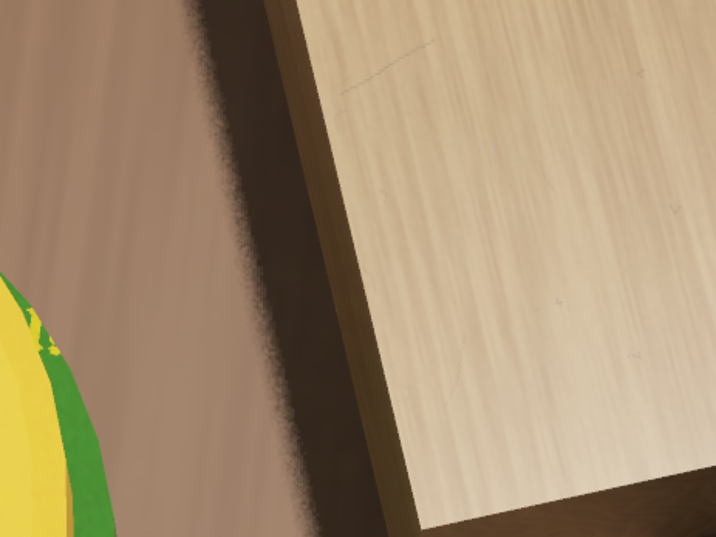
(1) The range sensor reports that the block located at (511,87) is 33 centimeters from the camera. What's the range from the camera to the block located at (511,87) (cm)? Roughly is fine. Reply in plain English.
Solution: The stated value is 33 centimeters.
